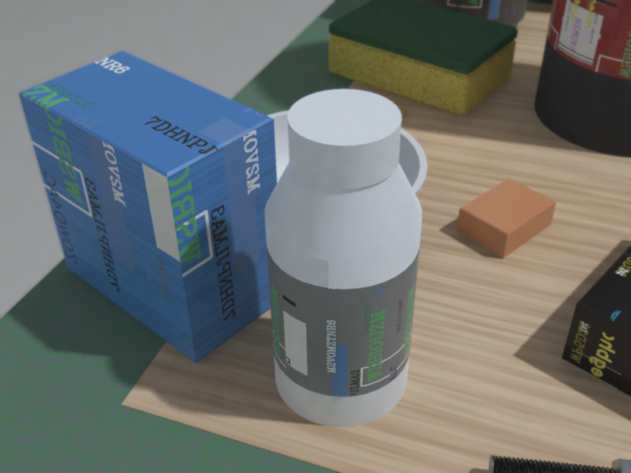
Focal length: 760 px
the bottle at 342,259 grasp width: 4.3 cm
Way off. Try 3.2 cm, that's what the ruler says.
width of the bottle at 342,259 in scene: 3.2 cm
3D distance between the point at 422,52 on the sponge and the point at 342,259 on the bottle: 16.5 cm
